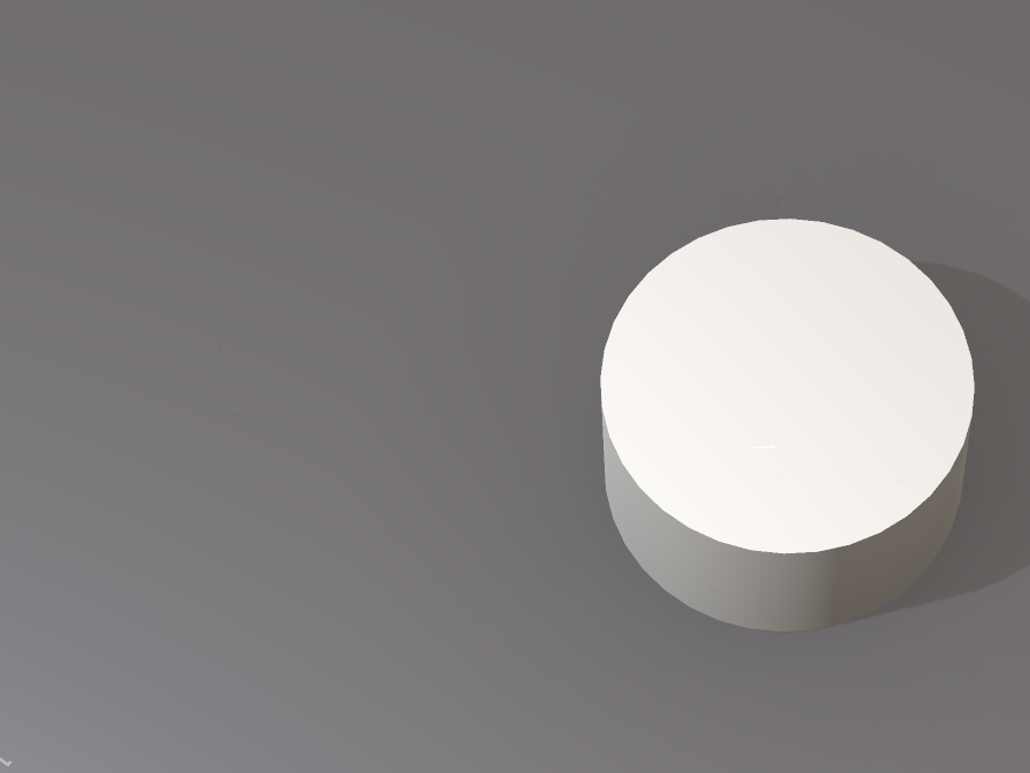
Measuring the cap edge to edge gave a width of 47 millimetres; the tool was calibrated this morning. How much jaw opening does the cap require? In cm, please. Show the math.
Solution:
Real size = 4.7 cm (as stated)
There's nothing to calculate: the width is 4.7 cm.
